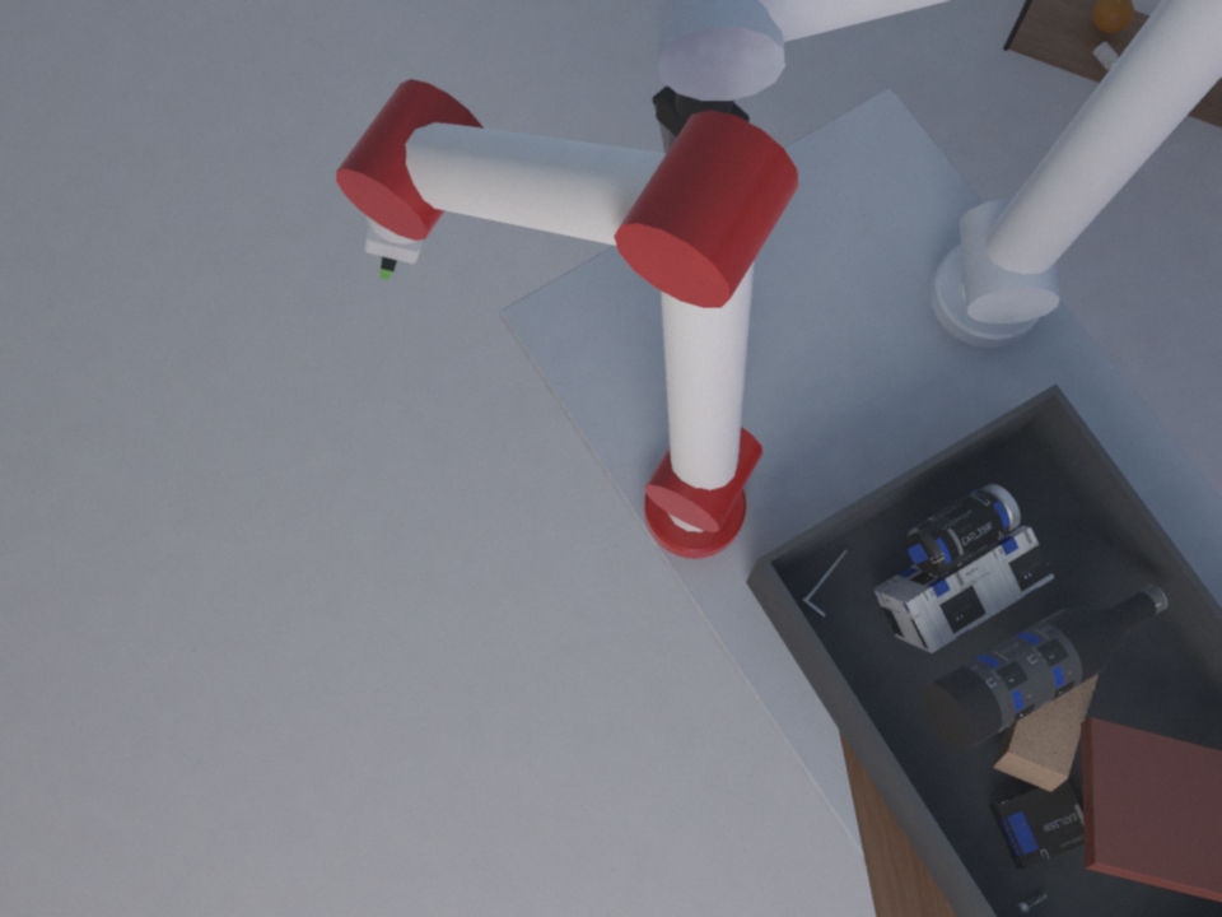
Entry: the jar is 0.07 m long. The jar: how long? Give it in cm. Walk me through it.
Real size ≈ 7.0 cm (your figure)
There's nothing to calculate: the length is 7.0 cm.
